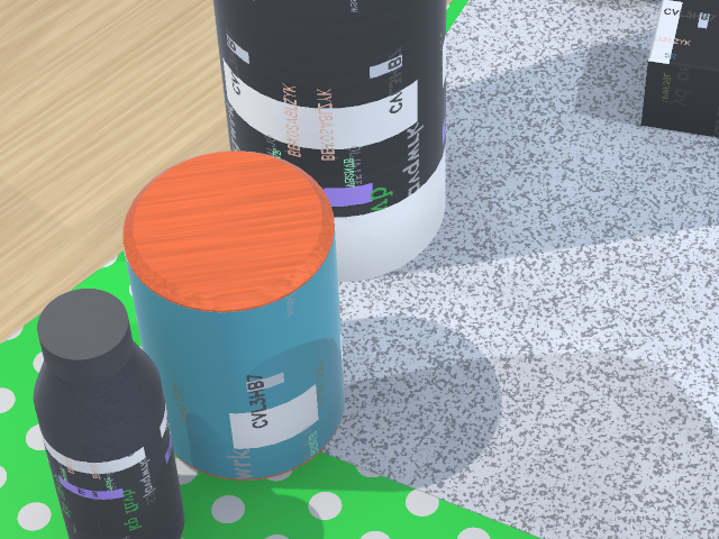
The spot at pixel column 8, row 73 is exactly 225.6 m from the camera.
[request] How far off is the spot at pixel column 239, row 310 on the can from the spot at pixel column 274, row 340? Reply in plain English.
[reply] About 2.4 cm.
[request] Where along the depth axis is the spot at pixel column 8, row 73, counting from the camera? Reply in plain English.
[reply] I think there's been a mix-up: it looks like 225.6 cm, not 225.6 m.
